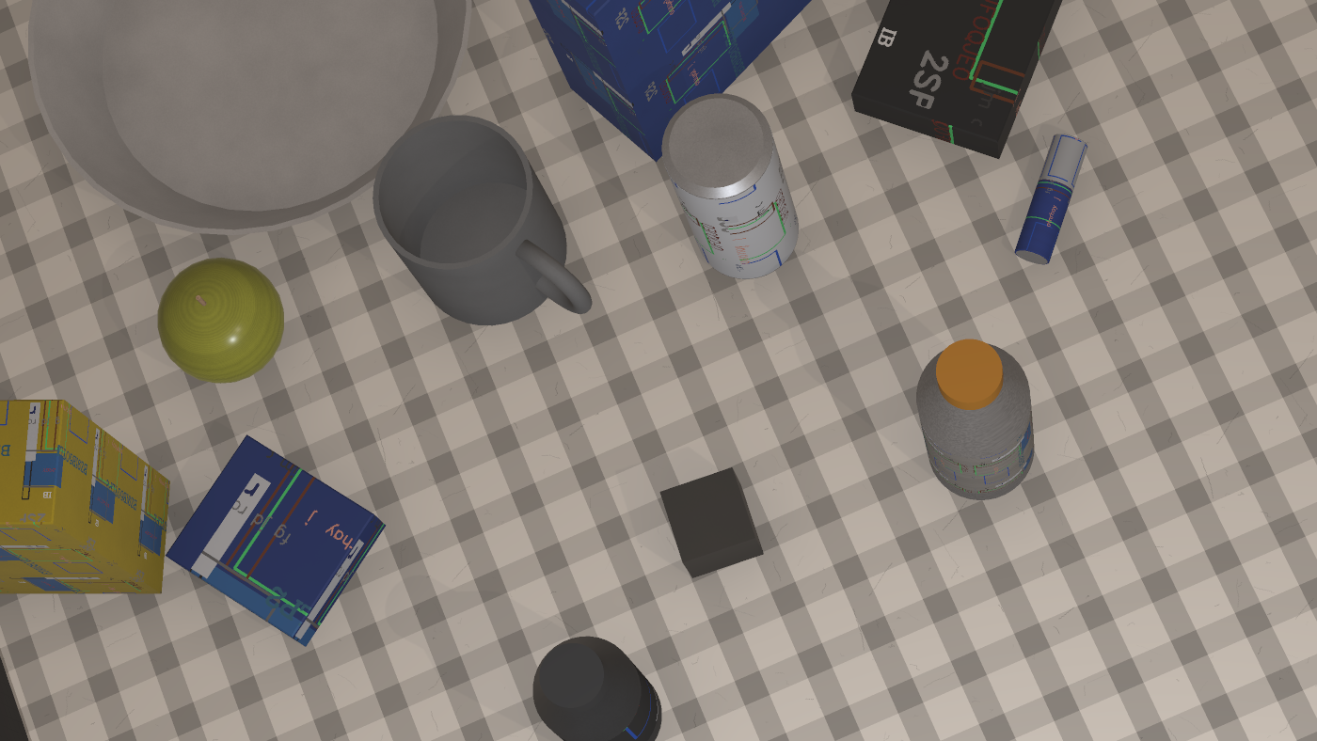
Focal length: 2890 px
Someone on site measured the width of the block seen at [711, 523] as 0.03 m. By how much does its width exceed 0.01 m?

It works out to 0.02 m.

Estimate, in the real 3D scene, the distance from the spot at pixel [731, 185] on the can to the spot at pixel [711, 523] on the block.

Straight line: 0.13 m.

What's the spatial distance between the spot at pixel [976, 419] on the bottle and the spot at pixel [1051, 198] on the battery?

0.14 m

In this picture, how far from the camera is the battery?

That's 1.12 m.

